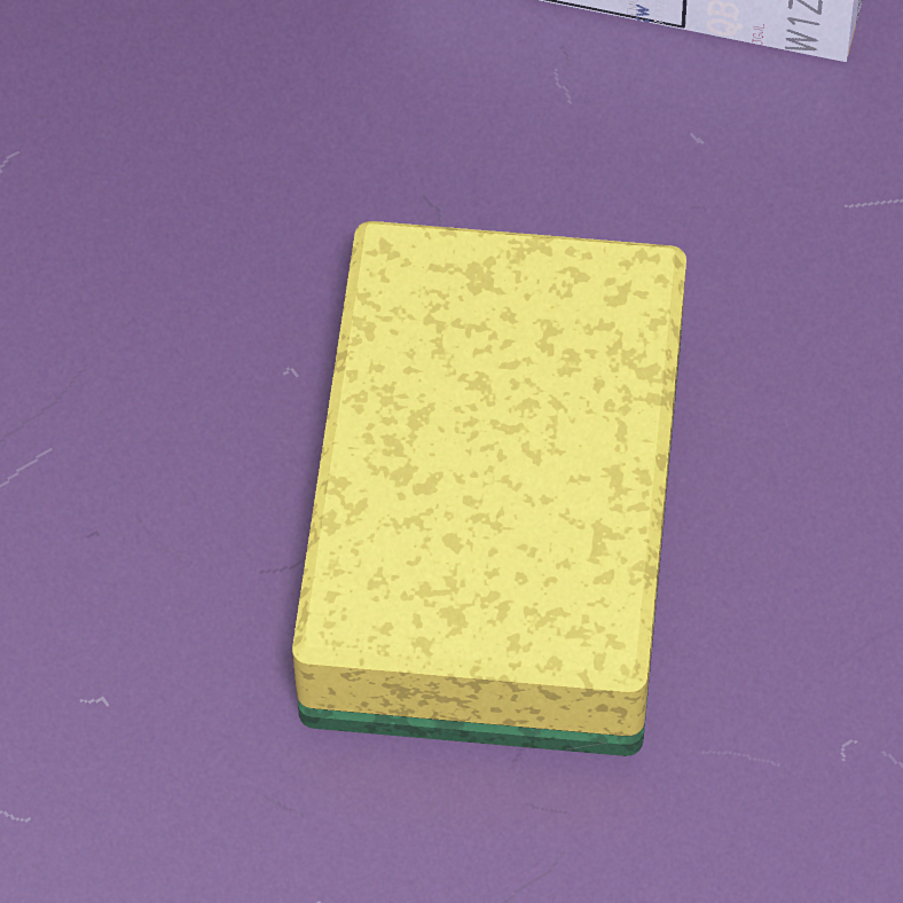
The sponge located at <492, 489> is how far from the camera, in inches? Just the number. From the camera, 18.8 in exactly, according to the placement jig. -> 18.8
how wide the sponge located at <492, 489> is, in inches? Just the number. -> 1.7
